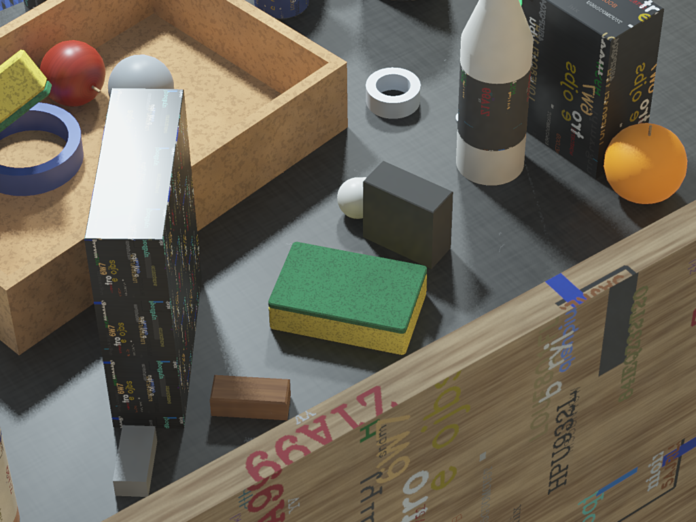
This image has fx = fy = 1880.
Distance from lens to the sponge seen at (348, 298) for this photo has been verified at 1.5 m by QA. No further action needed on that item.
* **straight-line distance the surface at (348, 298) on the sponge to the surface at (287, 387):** 0.1 m.
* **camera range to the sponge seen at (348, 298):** 1.5 m.
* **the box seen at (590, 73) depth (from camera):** 1.6 m.
